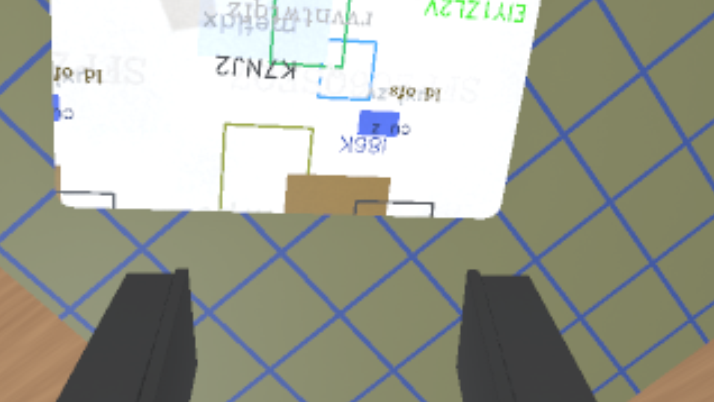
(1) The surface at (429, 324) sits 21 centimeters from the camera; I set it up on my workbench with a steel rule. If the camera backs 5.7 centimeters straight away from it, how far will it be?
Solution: 26.7 centimeters
